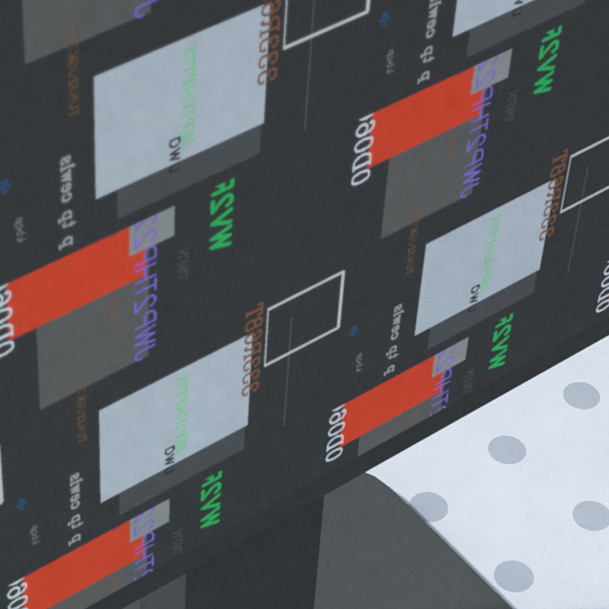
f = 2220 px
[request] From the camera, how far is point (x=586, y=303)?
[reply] about 29 inches
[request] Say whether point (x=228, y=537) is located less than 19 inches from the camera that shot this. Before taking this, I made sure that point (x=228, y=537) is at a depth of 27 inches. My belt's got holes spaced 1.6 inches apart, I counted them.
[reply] no
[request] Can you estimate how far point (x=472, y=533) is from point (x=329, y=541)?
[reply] about 2 inches
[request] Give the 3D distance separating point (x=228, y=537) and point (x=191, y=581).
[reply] about 1 inch
